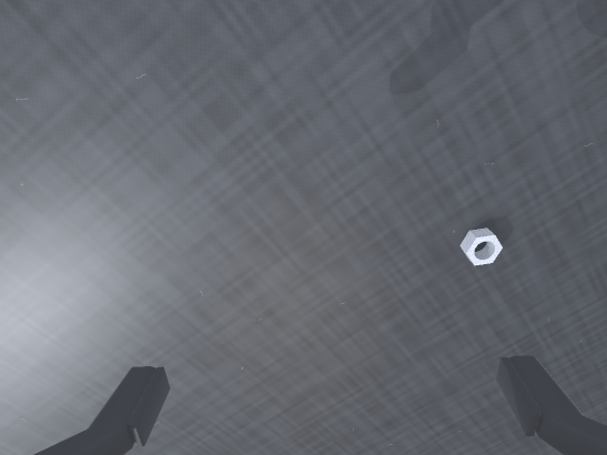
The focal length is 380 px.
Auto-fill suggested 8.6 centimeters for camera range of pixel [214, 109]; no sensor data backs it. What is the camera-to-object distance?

Pixel [214, 109] sits 19.4 centimeters from the camera.

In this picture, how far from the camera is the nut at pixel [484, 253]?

Seen from the camera, the nut at pixel [484, 253] lies at a depth of 23 centimeters.

